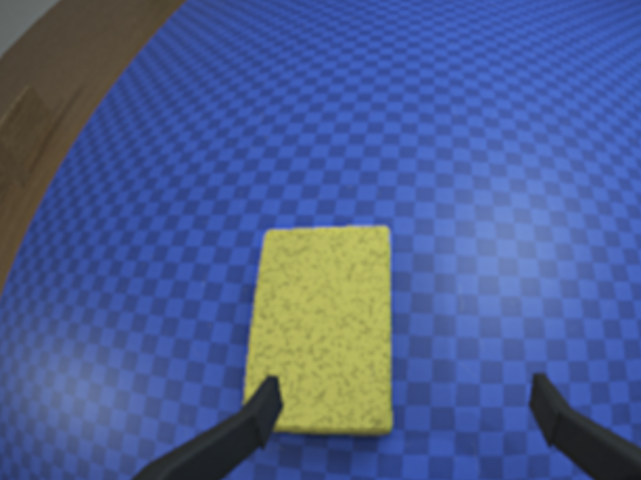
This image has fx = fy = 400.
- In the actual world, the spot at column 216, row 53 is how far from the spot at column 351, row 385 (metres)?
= 0.392
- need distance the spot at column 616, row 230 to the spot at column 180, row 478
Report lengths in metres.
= 0.279
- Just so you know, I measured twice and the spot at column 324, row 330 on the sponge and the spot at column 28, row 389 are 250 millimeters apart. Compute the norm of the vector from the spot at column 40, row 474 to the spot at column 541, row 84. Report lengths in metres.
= 0.519
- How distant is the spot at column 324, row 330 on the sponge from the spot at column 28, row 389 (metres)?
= 0.25
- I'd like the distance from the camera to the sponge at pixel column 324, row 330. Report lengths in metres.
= 0.191
